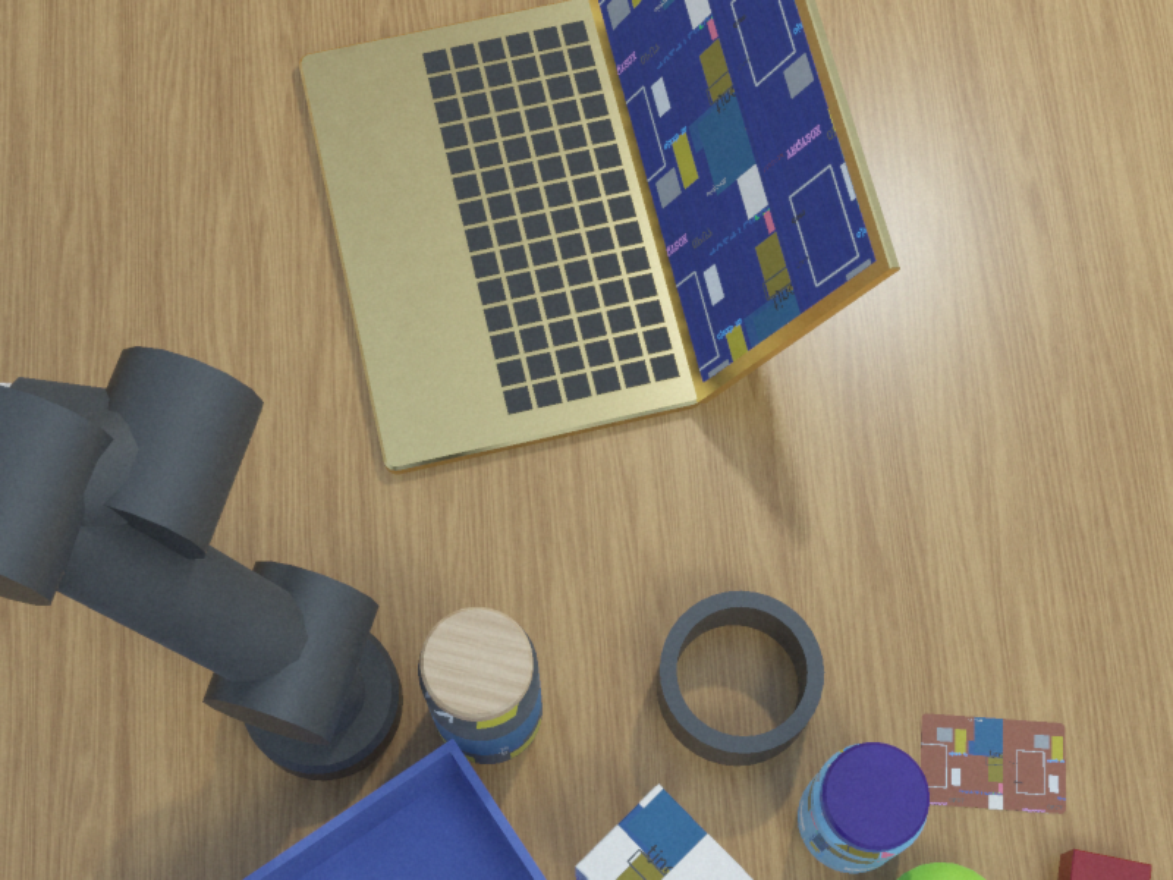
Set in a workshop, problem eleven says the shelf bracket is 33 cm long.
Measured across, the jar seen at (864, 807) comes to 6 cm.
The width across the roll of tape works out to 9.6 cm.
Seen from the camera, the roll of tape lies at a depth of 111.5 cm.
